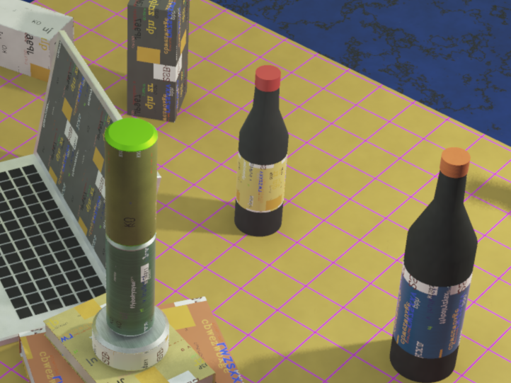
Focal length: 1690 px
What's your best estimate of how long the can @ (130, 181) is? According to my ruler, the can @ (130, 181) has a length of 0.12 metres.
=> The span of the can @ (130, 181) along its longest direction is 0.12 metres.
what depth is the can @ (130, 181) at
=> Relative to the camera, the can @ (130, 181) sits at a depth of 1.46 metres.
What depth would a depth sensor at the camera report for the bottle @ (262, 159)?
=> The bottle @ (262, 159) has a depth from the camera of 1.75 metres.
